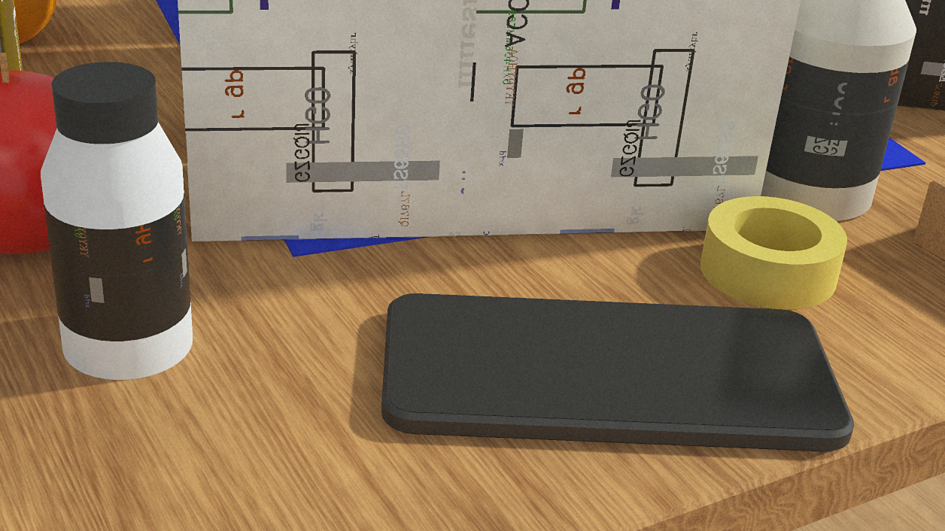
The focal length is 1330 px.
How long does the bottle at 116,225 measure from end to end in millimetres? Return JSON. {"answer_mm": 100}
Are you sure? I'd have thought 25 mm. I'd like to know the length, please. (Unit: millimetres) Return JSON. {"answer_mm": 100}
